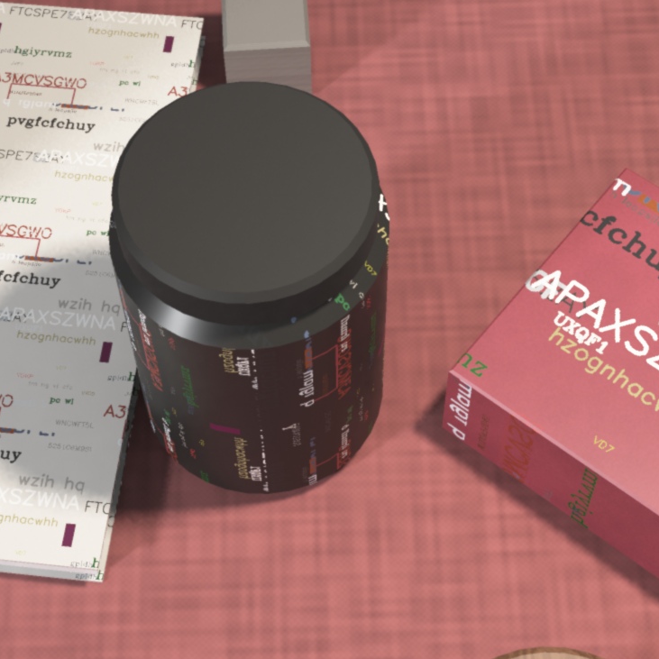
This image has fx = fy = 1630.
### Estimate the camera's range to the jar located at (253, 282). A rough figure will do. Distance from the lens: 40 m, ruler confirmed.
40 m can't be right. It looks like about 40 cm.

